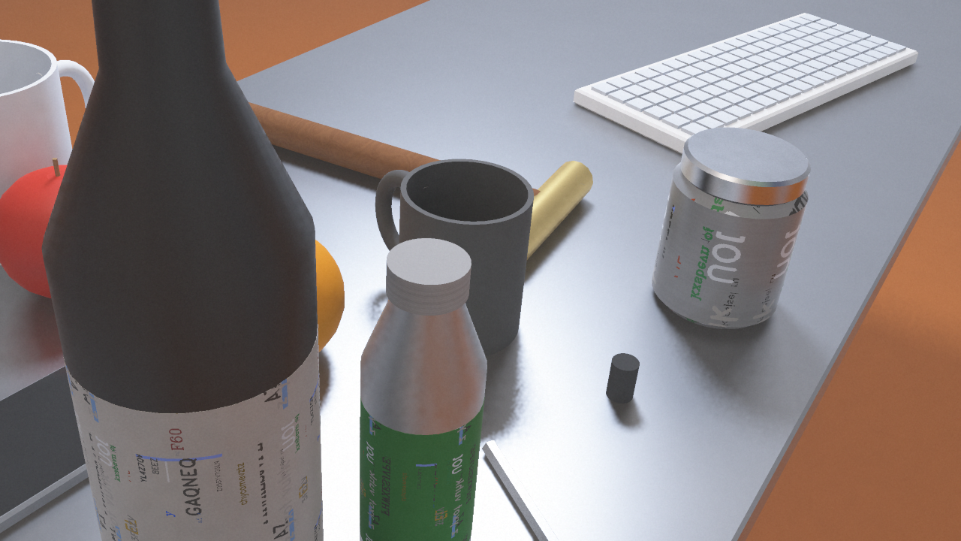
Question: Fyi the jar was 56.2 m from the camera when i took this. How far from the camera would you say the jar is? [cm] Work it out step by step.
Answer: 56.2 m can't be right, so I'll go by the picture.
True size ≈ 7.4 cm
Endpoints: (664, 215), (795, 241)
Size in pixels = √((795 - 664)² + (241 - 215)²) = 134 px
Focal length ≈ 990 px
Depth = focal length · true size / size in pixels = 990 · 7.4 / 134 = 54.7 cm
